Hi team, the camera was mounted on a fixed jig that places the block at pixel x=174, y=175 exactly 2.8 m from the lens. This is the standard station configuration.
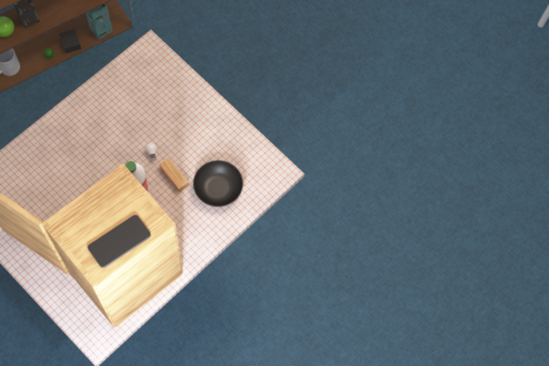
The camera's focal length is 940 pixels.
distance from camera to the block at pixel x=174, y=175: 2.8 m.
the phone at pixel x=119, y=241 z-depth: 2.3 m.
